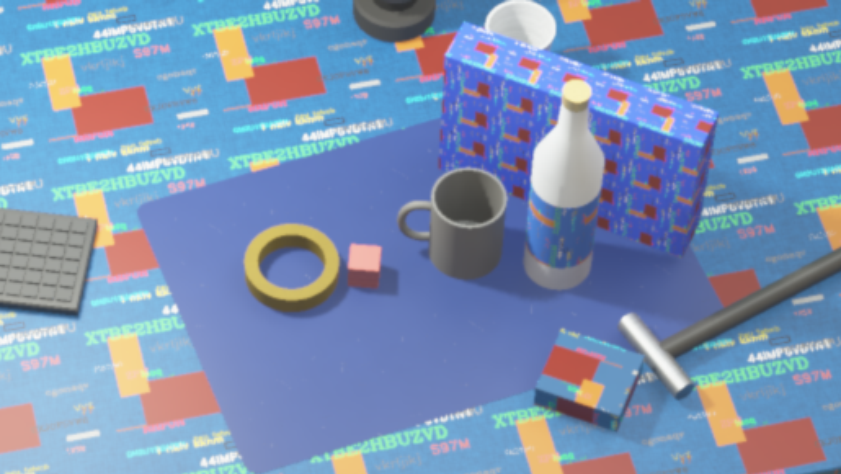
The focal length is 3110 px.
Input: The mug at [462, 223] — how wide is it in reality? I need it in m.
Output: 0.11 meters
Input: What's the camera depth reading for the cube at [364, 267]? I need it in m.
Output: 3.45 meters
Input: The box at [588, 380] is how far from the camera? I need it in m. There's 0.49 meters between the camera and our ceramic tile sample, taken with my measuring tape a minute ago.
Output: 3.37 meters
